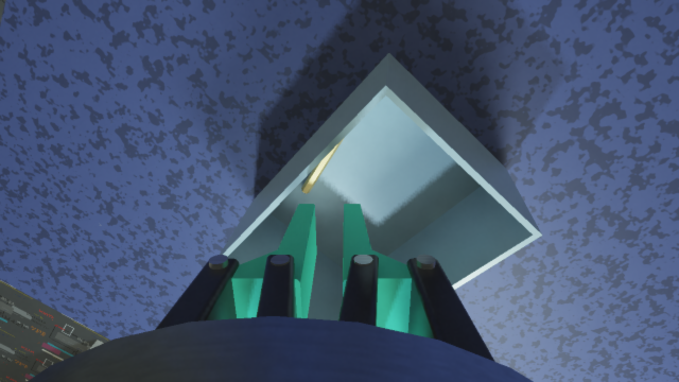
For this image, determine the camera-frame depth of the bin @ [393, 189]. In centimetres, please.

Approx. 19.2 centimeters

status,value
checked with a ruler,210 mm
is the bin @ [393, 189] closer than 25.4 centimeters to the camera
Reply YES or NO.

YES

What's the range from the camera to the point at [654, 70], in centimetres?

Approx. 16.7 centimeters

